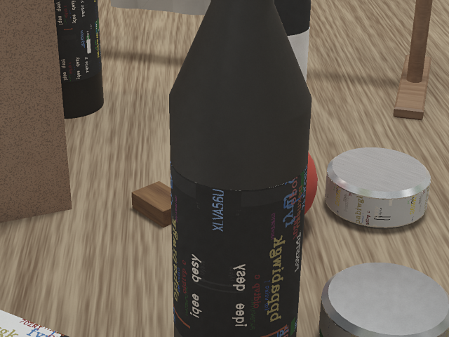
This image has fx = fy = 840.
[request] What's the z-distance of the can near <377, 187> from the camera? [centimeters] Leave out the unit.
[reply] 67
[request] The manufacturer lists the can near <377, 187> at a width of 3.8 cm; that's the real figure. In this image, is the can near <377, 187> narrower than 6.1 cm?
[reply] yes
